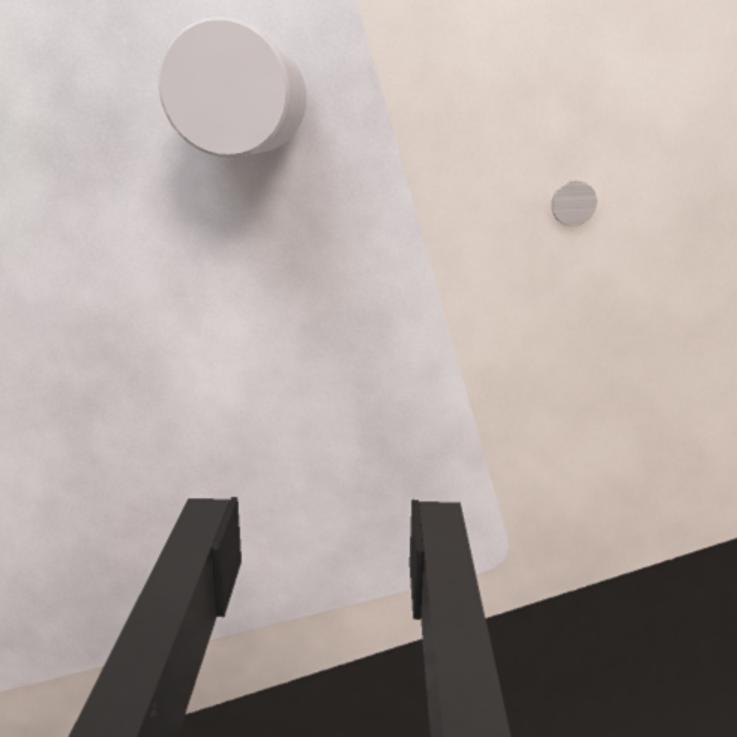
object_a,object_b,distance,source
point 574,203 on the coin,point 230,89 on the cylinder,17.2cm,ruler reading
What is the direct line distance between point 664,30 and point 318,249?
19.1cm.
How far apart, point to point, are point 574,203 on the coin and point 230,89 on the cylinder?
17.2cm.
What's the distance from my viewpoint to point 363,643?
42.5cm.
